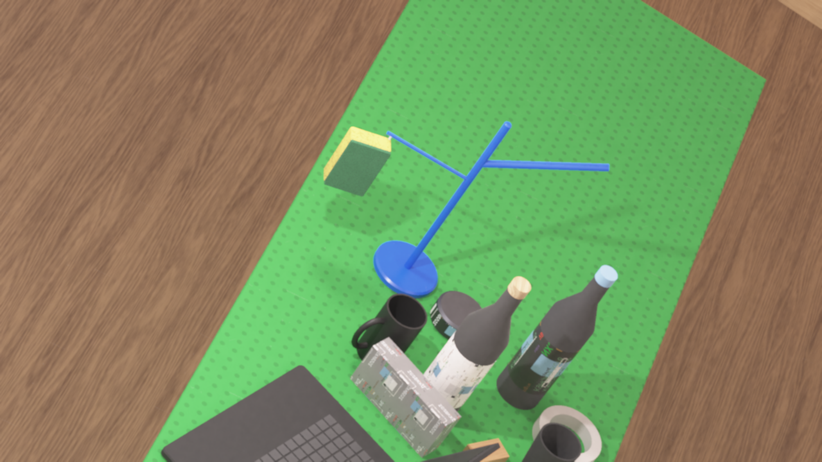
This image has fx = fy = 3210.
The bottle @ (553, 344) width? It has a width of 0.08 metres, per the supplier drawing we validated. 0.08 metres
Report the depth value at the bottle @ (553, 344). Depth: 5.27 metres.
